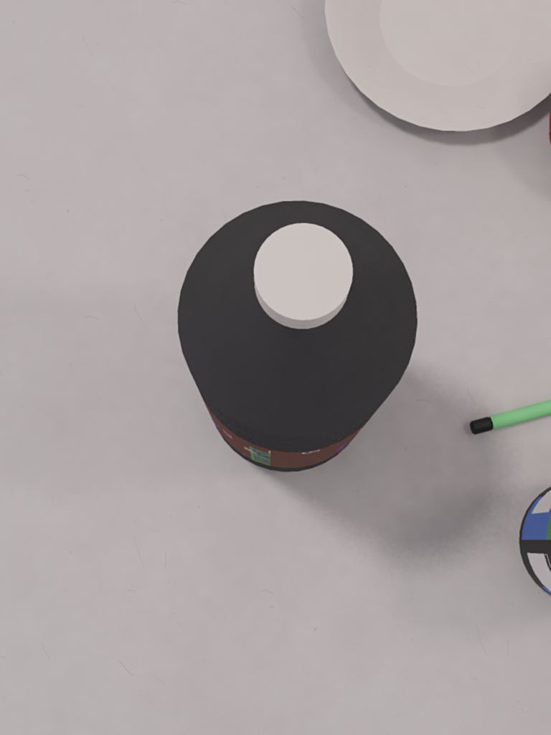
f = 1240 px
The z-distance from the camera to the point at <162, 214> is 69.9 centimeters.
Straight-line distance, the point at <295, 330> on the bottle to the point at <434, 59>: 36.4 centimeters.
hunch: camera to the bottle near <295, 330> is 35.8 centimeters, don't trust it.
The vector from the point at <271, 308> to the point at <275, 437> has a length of 9.5 centimeters.
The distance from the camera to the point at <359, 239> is 43.6 centimeters.
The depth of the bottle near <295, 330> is 39.4 centimeters.
